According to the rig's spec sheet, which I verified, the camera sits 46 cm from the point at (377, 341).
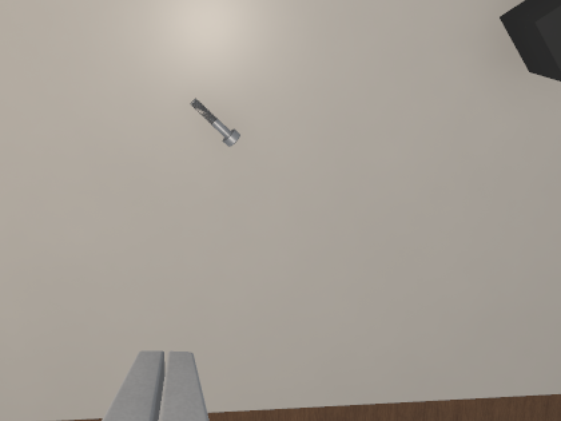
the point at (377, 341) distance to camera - 46 cm
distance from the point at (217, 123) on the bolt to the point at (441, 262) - 19.1 cm
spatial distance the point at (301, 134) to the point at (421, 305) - 16 cm
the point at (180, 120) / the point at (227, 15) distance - 7.4 cm
